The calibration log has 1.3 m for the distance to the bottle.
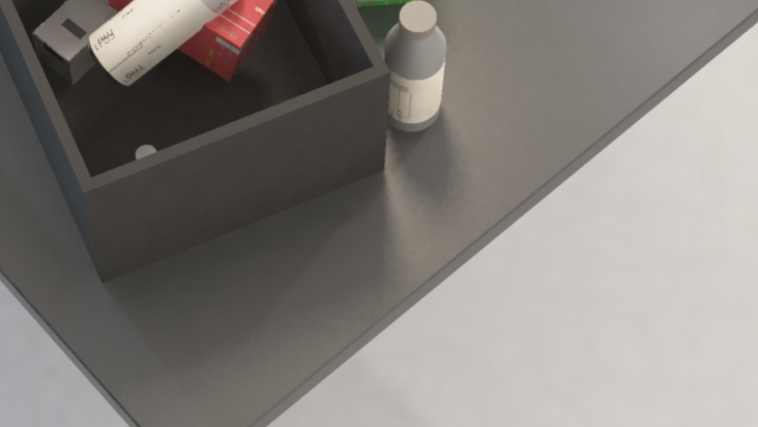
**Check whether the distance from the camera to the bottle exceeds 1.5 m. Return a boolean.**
False

